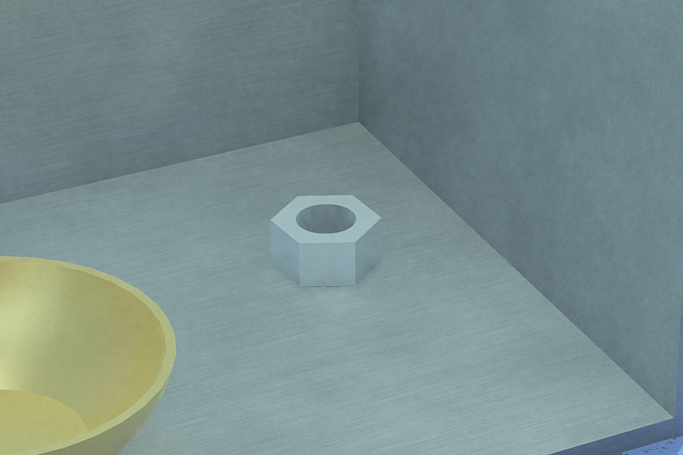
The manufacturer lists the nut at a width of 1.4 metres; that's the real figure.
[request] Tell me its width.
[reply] It looks closer to 0.037 metres, so I'd double-check that 1.4 metres.
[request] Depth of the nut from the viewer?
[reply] 0.973 metres
